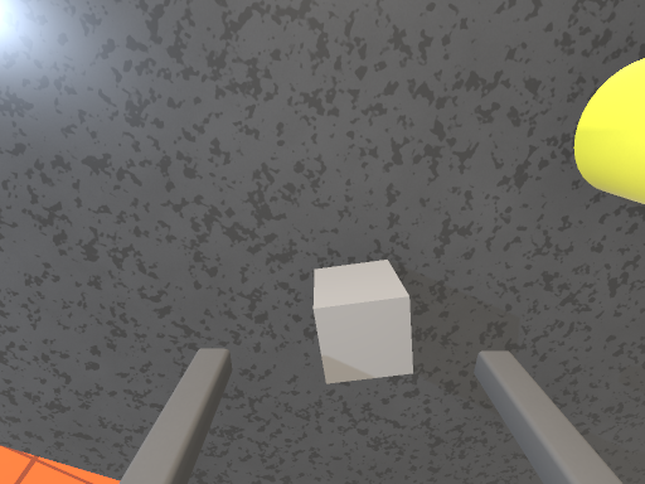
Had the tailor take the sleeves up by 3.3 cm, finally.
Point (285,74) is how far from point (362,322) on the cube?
It comes to 10.7 cm.
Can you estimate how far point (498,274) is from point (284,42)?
Just about 15 cm.
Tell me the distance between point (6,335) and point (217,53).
Approximately 19 cm.
